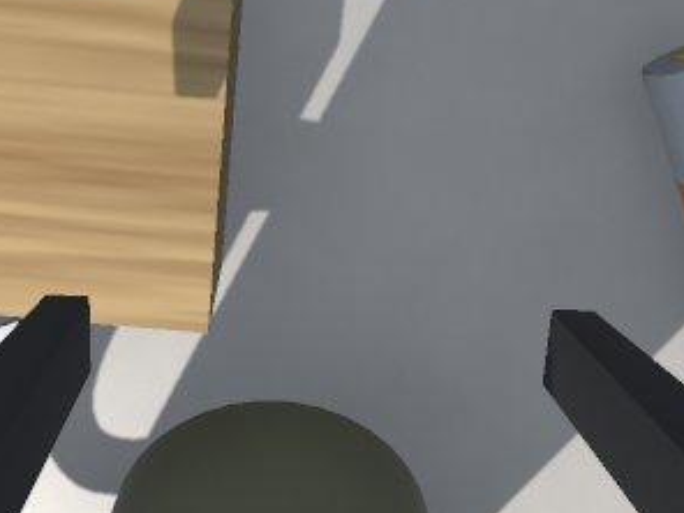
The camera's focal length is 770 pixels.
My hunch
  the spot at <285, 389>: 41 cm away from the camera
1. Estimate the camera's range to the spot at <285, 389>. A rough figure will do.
19 cm
